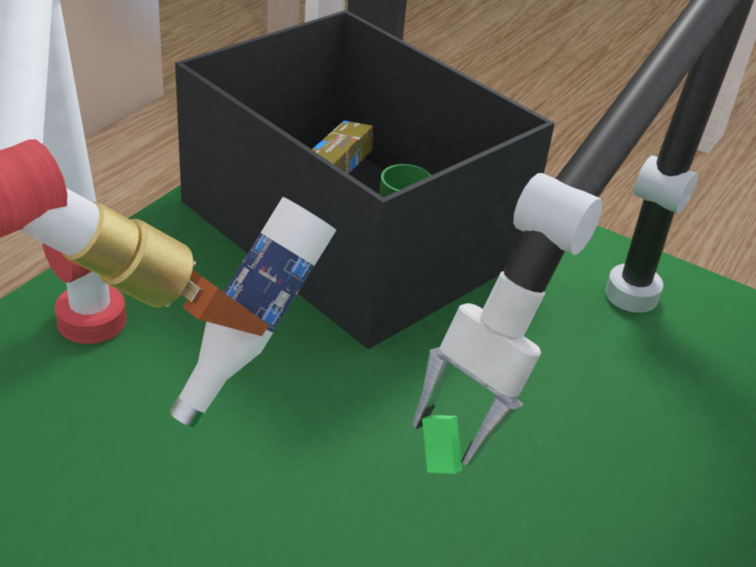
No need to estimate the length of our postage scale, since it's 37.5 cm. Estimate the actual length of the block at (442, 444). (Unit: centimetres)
5.6
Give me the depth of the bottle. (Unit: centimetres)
95.6
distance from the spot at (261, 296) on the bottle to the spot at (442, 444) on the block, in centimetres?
22.8
